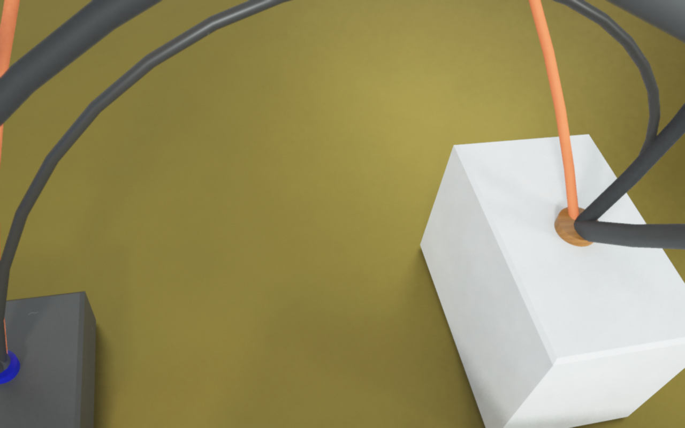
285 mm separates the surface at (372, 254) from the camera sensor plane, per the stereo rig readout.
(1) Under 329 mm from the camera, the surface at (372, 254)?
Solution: Yes
